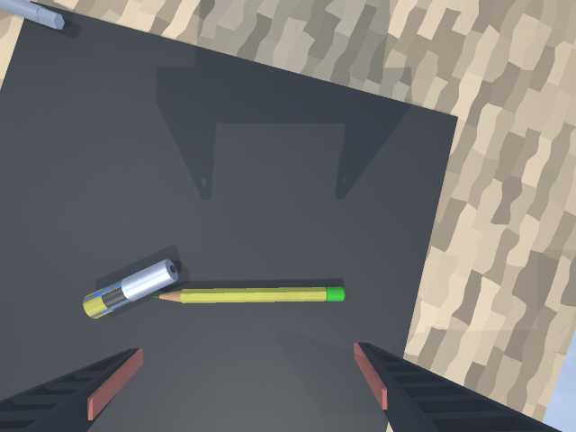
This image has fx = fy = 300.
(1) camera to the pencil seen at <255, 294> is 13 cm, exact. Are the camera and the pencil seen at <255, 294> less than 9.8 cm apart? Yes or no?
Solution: No.
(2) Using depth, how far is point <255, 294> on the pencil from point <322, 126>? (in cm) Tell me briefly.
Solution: 8.3 cm
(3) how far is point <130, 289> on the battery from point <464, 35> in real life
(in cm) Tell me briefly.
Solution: Straight line: 19.5 cm.
